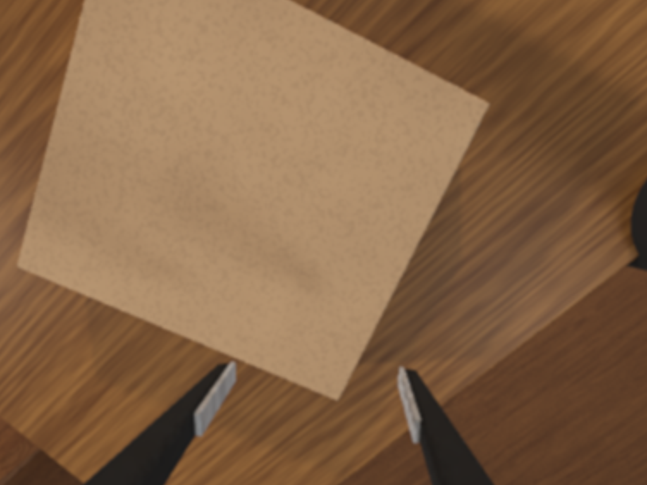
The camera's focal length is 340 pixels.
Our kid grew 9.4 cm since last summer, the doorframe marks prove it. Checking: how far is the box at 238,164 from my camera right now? 18.5 cm
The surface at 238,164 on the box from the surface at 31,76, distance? 15.9 cm
